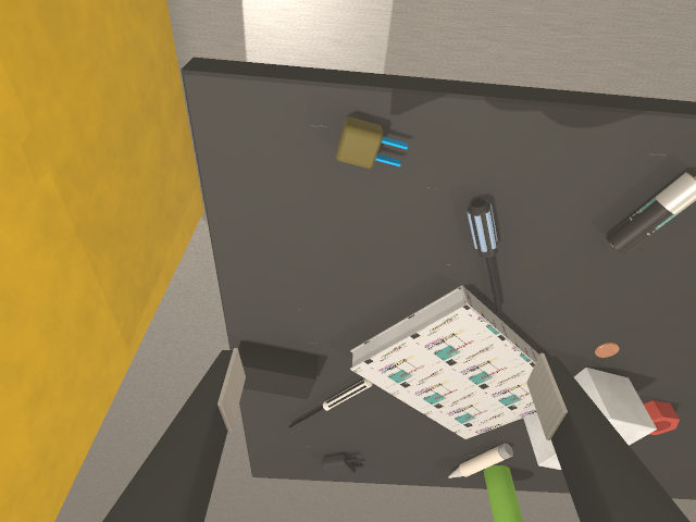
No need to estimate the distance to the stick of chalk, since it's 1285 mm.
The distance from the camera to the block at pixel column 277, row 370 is 410 mm.
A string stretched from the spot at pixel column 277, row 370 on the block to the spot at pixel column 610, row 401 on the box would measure 330 mm.
